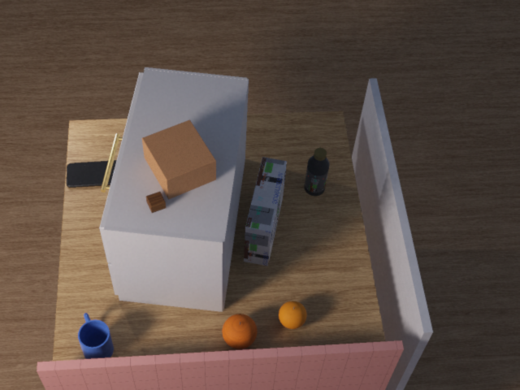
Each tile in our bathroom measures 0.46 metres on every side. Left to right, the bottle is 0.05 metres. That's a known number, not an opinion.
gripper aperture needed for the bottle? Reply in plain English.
0.05 metres
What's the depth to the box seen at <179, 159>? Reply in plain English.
1.5 metres.
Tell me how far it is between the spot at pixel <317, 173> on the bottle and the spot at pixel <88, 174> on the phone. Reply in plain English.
I get 0.54 metres.
